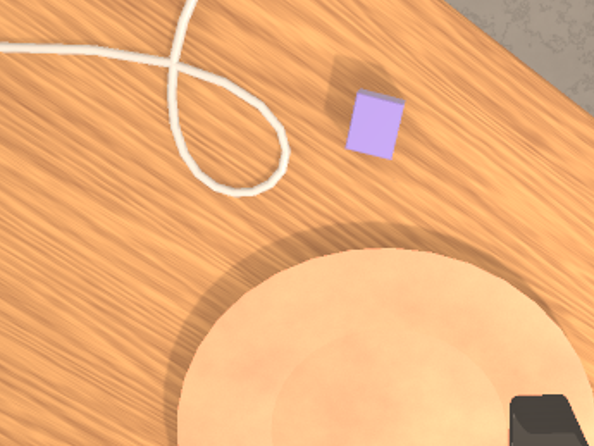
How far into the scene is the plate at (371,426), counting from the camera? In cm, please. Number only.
43.7
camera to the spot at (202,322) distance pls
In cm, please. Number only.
44.1
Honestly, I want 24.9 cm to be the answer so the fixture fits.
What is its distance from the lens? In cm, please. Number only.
44.1
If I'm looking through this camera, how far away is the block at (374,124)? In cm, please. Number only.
37
